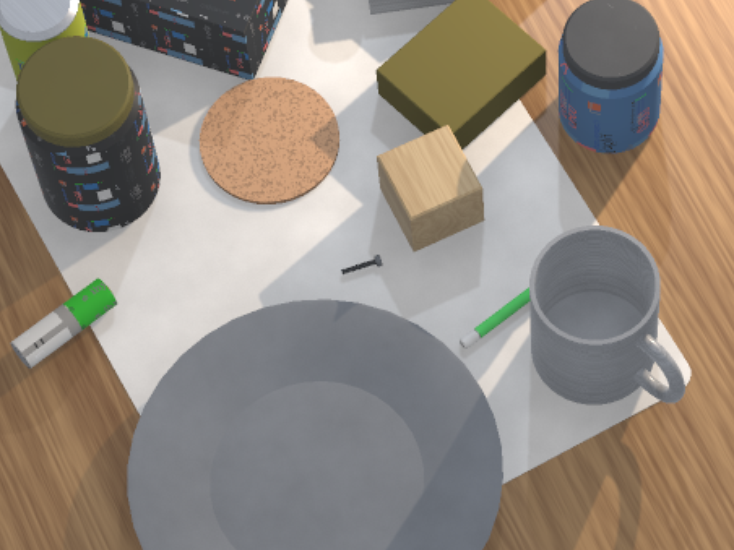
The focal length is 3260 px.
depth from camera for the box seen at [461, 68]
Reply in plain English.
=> Roughly 7 ft.
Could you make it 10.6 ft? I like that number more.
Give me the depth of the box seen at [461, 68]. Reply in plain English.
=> Somewhere near 7 ft.
